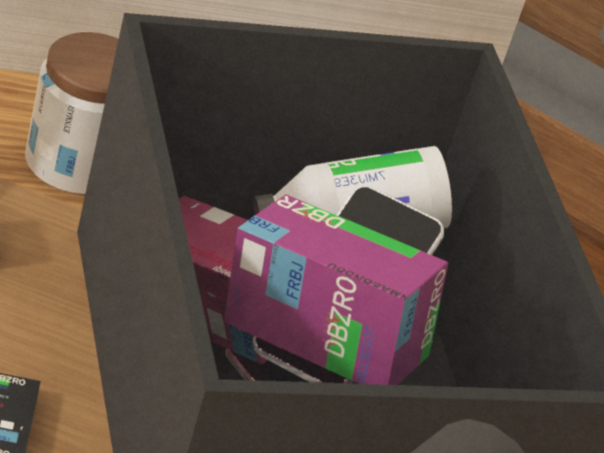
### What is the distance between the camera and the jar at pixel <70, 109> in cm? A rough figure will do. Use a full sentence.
The jar at pixel <70, 109> has a depth from the camera of 164 cm.

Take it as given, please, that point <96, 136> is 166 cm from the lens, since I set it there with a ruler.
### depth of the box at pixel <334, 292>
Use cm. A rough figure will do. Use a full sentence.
The box at pixel <334, 292> has a depth from the camera of 135 cm.

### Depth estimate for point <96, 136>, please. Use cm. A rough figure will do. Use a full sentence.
In camera coordinates, point <96, 136> has a depth of 166 cm.

